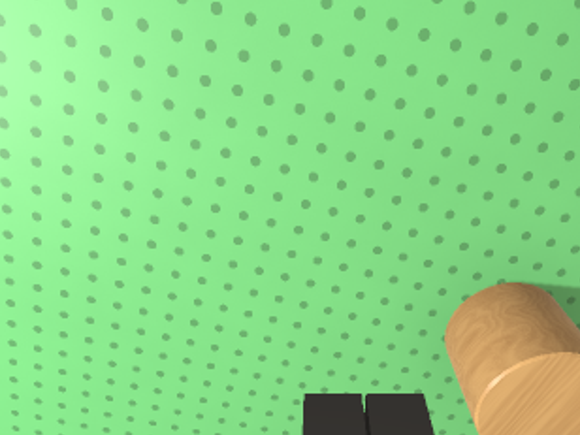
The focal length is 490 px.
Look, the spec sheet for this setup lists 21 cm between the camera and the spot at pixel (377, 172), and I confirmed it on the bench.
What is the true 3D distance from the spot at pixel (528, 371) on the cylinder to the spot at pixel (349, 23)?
14.6 cm
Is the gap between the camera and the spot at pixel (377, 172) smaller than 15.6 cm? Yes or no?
no
